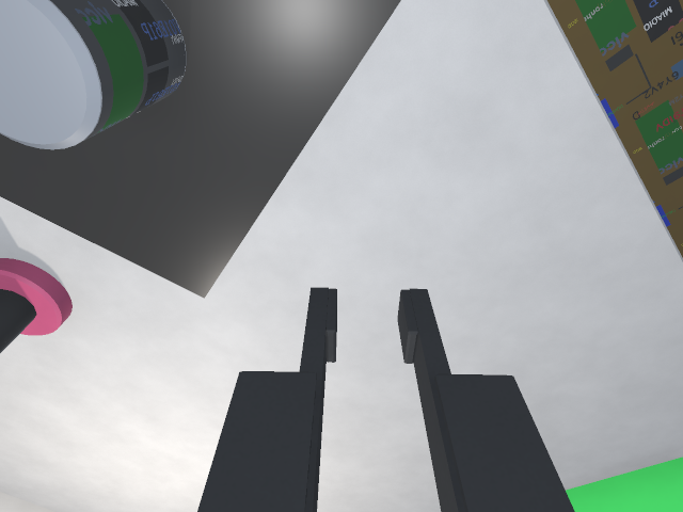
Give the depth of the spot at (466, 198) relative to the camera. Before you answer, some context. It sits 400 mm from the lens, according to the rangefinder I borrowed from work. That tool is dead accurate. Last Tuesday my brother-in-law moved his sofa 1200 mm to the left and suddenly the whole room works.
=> 400 mm from the camera.
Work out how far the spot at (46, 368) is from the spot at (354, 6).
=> I get 685 mm.
